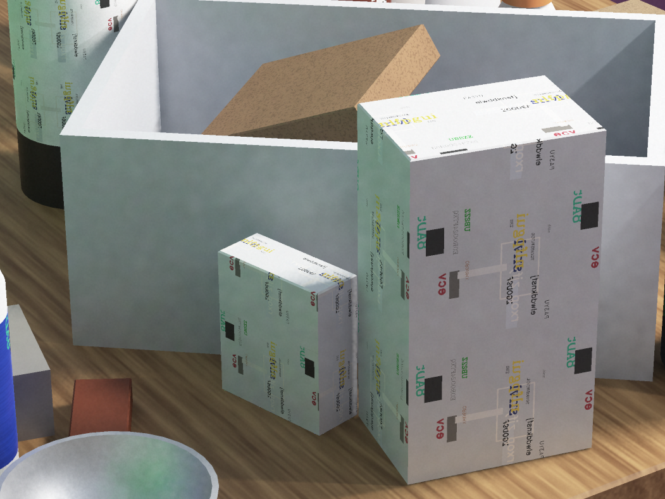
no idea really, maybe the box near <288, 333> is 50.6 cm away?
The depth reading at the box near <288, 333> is 117.2 cm.
